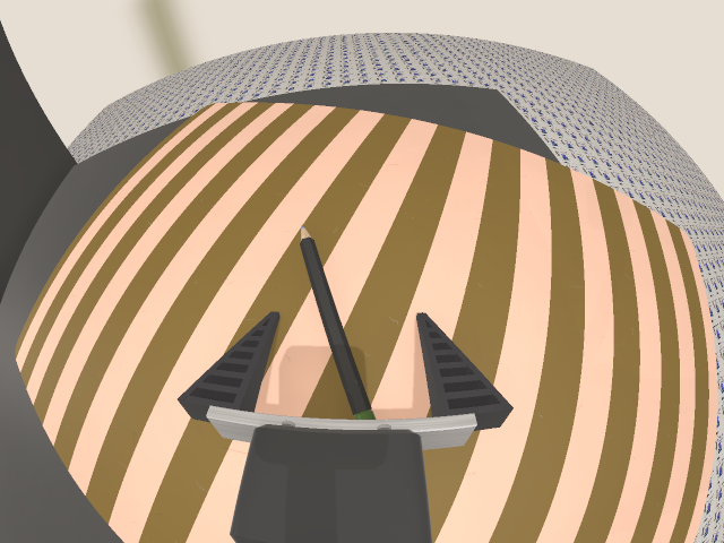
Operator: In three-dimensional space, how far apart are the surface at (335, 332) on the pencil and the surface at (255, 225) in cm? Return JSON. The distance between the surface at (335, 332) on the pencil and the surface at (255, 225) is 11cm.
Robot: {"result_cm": 11}
